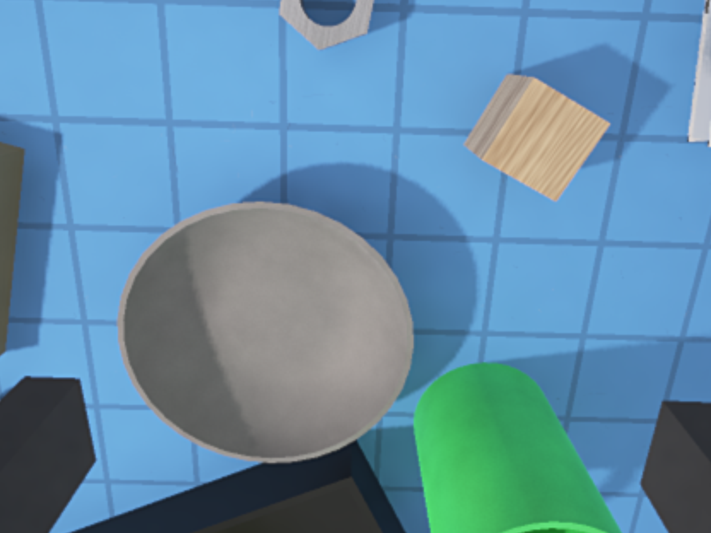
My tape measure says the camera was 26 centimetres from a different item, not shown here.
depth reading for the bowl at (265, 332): 29 centimetres.
